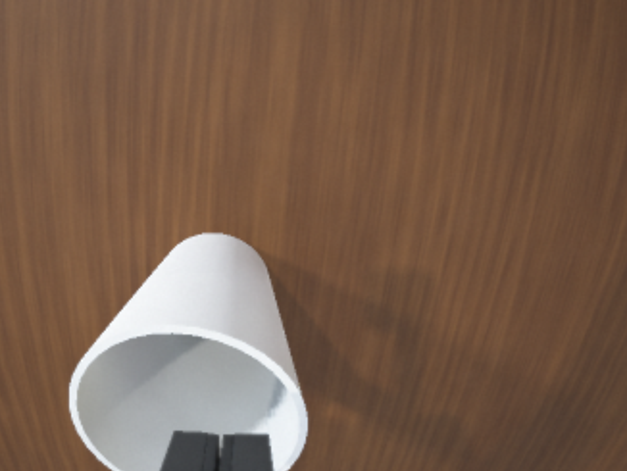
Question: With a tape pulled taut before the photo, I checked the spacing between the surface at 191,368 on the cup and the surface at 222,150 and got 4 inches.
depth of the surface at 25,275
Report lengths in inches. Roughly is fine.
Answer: 9 inches

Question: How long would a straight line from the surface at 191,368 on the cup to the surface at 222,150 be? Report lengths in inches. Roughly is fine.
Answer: 4 inches

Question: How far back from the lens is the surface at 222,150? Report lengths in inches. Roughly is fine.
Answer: 8 inches

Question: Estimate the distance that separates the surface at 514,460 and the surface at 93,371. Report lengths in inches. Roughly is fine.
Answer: 12 inches

